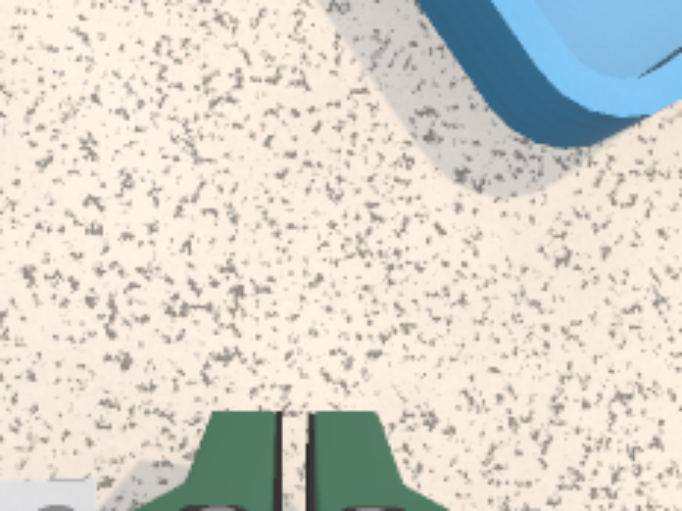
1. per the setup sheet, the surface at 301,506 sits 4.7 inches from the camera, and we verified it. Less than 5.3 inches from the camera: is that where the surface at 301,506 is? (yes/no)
yes
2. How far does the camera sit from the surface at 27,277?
4.6 inches
